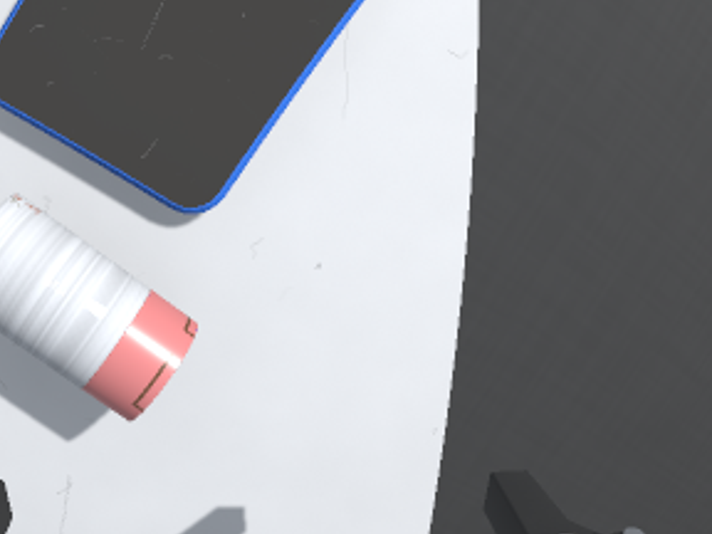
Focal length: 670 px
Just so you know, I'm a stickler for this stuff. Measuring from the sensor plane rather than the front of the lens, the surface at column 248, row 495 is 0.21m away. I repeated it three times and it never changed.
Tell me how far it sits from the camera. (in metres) 0.21m
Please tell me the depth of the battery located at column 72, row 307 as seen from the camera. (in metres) 0.15m
